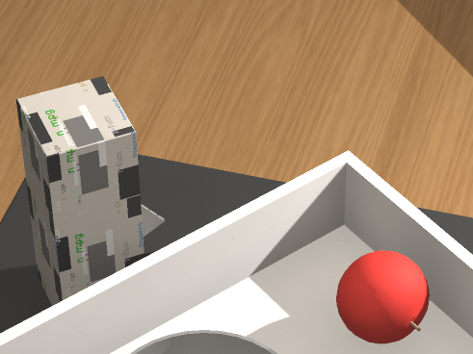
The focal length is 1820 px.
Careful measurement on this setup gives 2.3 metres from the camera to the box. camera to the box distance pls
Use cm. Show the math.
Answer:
Depth = 230.0 cm, as given
There's nothing to calculate: the depth is 230.0 cm.
